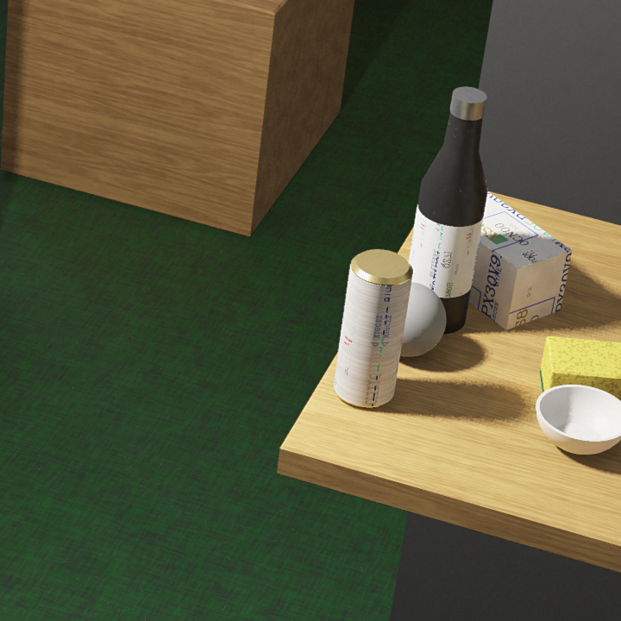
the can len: 0.14m.
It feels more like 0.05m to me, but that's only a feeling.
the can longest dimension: 0.14m.
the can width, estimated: 0.05m.
